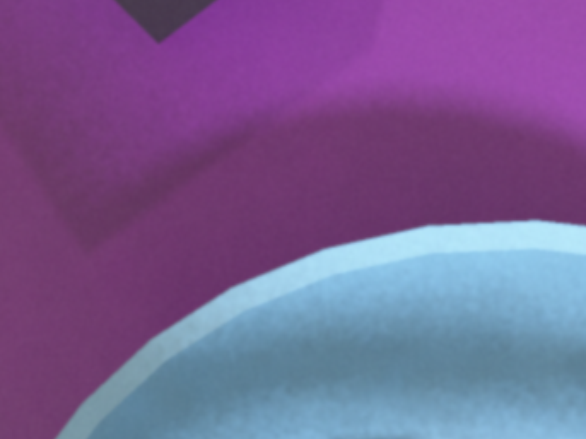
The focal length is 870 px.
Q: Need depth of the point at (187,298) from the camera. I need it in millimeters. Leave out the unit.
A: 138
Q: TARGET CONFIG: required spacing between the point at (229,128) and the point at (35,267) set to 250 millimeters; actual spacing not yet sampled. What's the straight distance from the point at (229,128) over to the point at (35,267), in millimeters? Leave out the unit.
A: 40
